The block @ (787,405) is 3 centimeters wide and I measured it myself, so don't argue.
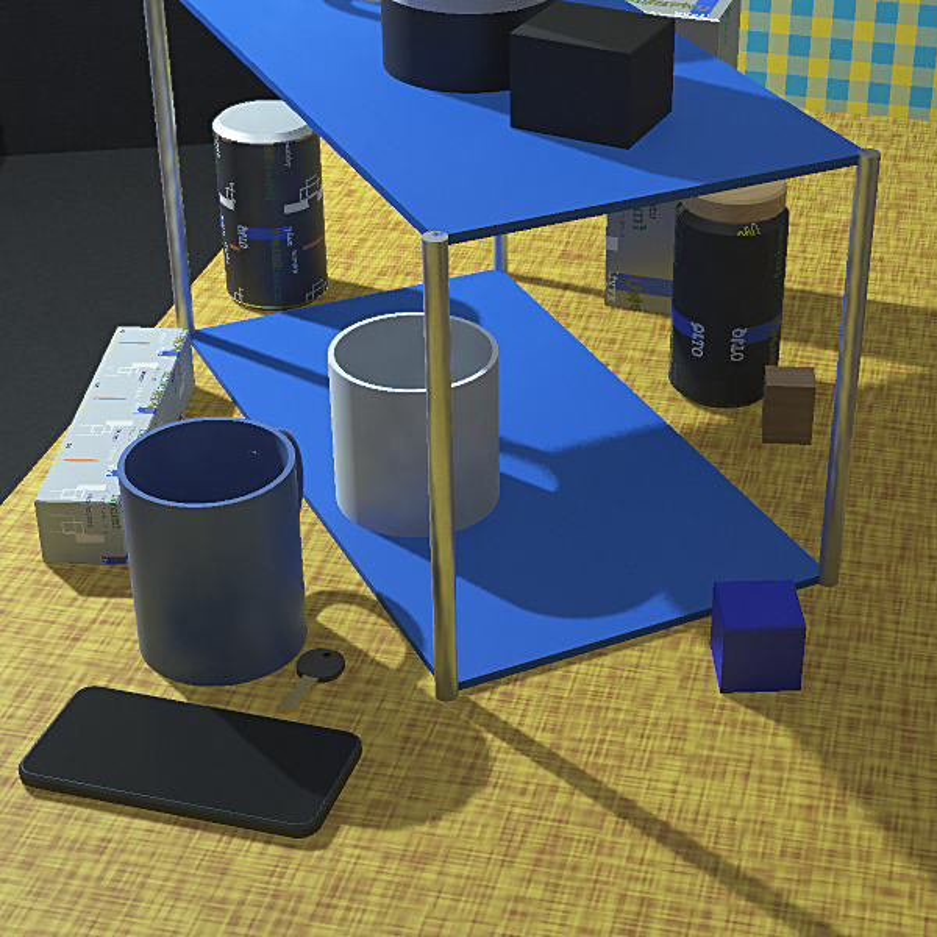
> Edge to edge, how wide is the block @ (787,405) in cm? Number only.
3
